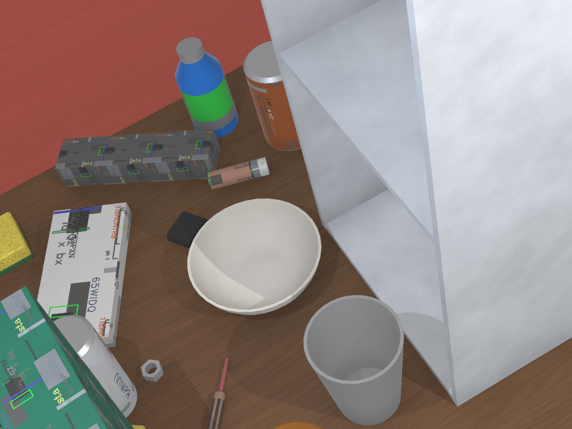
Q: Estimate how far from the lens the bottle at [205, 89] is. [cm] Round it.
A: 109
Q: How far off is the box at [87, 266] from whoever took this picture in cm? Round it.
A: 105
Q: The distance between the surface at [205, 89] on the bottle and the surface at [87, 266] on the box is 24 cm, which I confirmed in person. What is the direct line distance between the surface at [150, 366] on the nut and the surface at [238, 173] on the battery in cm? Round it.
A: 25
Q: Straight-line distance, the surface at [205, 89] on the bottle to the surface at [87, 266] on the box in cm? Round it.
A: 24
